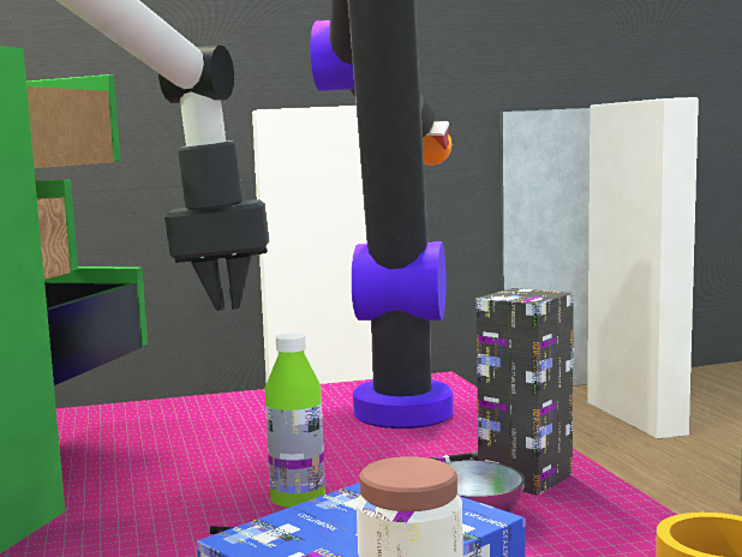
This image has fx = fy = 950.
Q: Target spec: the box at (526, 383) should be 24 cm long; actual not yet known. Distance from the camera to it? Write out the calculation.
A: Actual size: about 20.3 cm
Edges: (525, 289), (525, 491)
Apparent size = 491 - 289 = 202 px
Depth = focal length * actual size / apparent size = 950 * 20.3 / 202 = 95.5 cm
